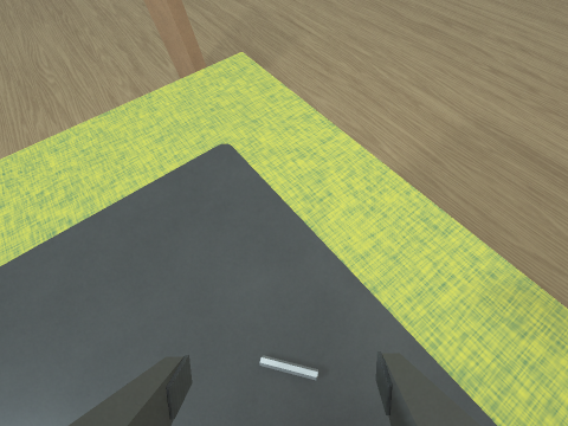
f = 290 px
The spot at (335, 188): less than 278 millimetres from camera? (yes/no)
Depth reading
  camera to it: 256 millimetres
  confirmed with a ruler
yes
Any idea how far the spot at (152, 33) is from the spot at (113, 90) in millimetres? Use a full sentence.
A string stretched from the spot at (152, 33) to the spot at (113, 90) would measure 488 millimetres.
